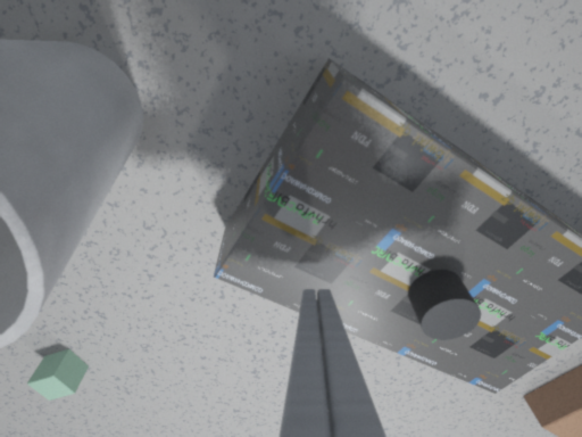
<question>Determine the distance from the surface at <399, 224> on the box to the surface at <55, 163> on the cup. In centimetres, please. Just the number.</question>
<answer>11.2</answer>
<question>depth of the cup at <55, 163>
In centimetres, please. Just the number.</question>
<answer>7.9</answer>
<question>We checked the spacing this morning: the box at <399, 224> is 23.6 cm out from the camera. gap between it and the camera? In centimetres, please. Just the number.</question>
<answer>23.6</answer>
